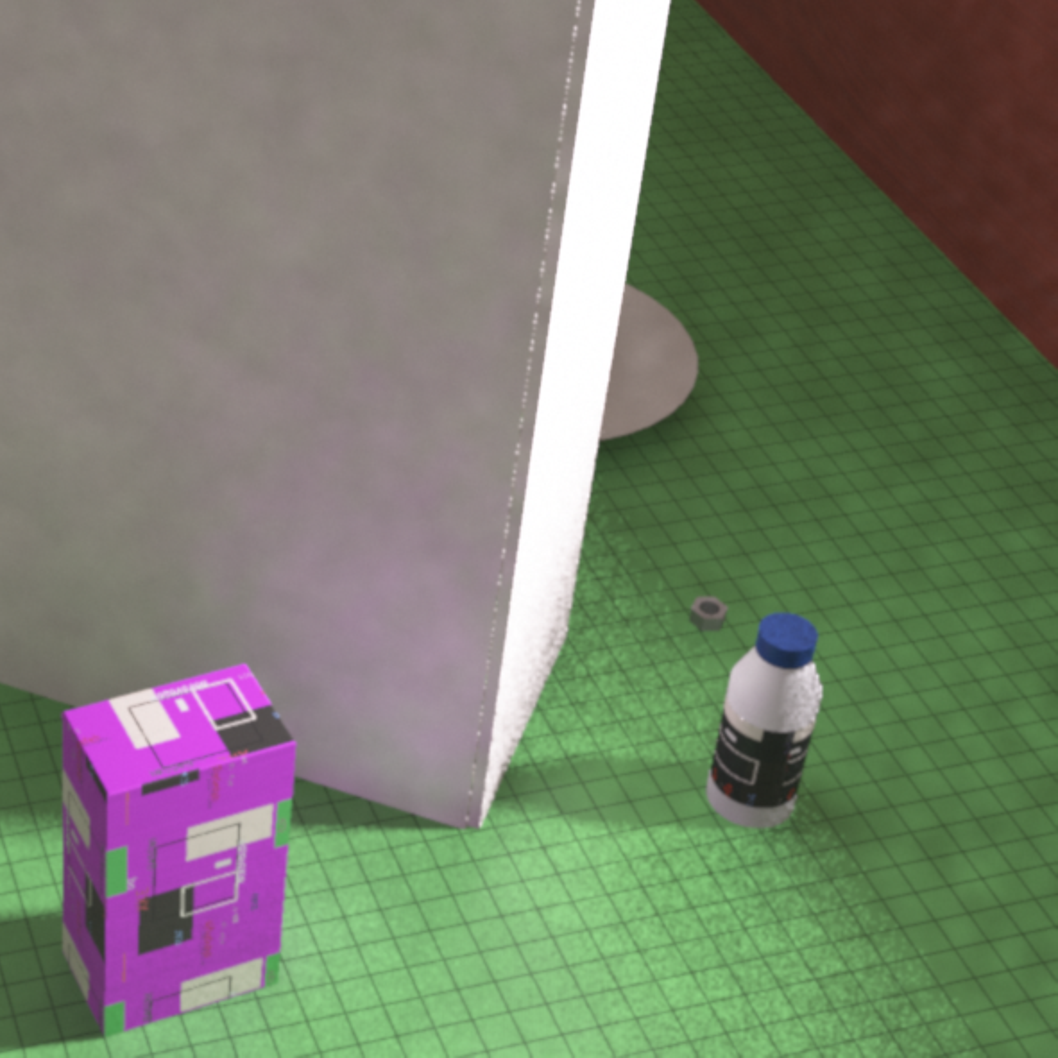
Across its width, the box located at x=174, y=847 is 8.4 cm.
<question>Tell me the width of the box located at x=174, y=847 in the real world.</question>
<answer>8.4 cm</answer>
